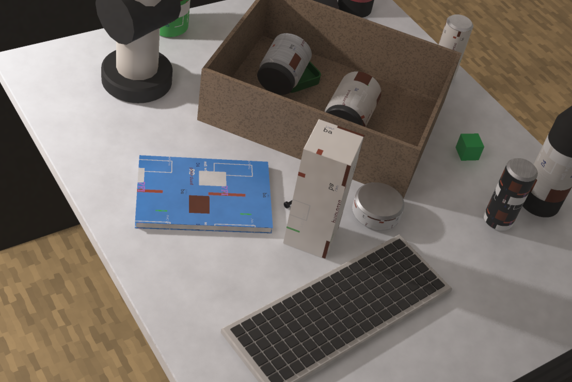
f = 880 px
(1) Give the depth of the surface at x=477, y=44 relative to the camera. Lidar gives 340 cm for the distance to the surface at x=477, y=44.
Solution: 340 cm
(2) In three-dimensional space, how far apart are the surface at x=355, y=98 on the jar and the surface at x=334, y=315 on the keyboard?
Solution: 44 cm
